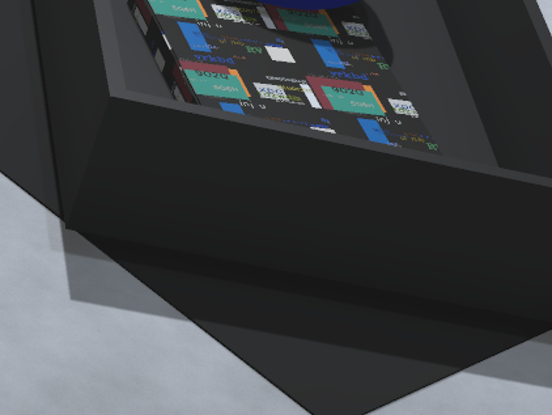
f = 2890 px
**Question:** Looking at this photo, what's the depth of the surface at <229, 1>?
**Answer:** 1.57 meters

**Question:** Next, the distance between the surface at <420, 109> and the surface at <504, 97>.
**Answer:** 0.05 meters

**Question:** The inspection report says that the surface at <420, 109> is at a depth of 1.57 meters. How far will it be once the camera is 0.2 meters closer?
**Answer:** 1.37 meters

